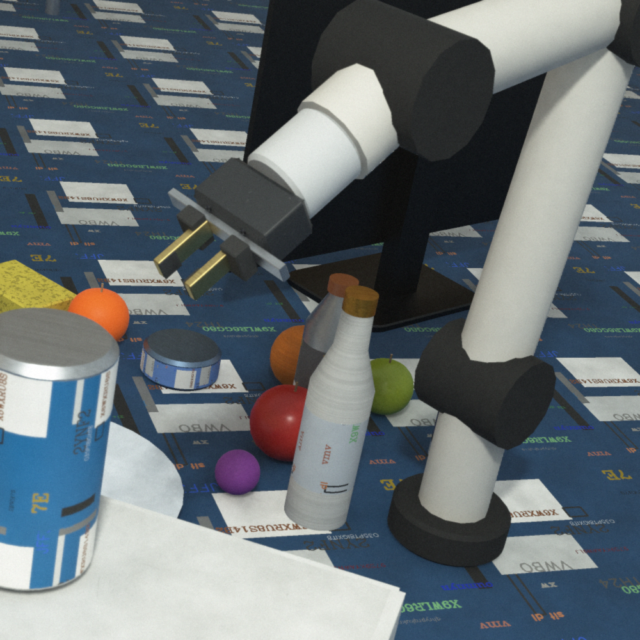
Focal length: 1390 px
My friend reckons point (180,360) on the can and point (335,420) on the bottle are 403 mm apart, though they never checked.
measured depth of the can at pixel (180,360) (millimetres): 1466
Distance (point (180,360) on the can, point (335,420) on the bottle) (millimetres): 282
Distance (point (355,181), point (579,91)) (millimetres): 563
